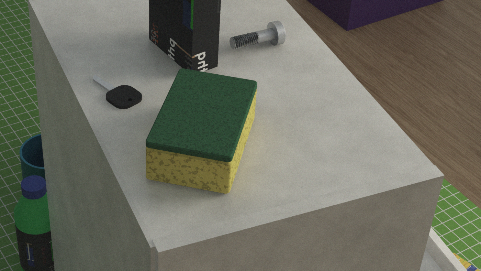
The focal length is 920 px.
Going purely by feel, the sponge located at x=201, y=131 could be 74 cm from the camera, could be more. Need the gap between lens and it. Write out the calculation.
Real size: about 7.8 cm
Edges: (154, 121), (247, 138)
Size in pixels = sqrt((247 - 154)^2 + (138 - 121)^2) = 95 px
Distance = focal length * real size / size in pixels = 920 * 7.8 / 95 = 75.5 cm
